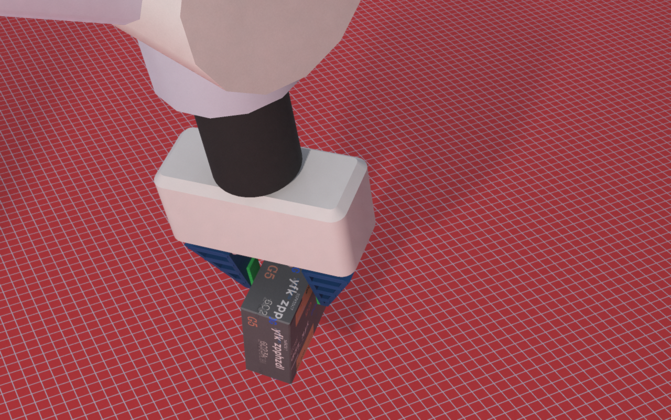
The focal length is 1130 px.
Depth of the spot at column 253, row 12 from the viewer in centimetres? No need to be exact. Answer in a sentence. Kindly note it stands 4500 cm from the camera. About 45 cm, going by the photo. Is 4500 cm a typo?
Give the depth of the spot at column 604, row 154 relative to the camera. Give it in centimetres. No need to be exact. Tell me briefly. Estimated at 101 cm.
